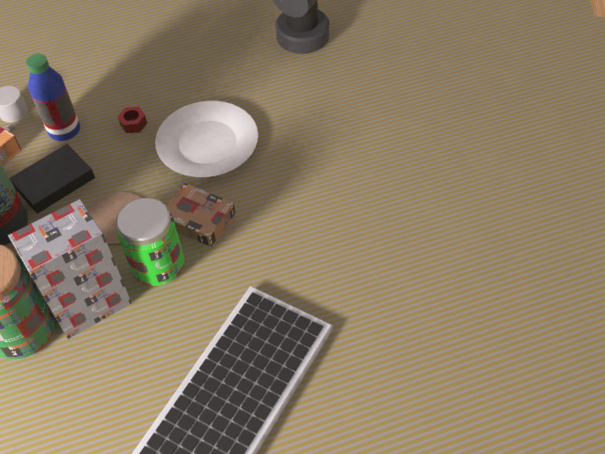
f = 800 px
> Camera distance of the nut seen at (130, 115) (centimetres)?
131.7
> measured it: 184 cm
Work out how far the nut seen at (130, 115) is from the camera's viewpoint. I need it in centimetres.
184
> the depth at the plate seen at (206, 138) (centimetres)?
179.9
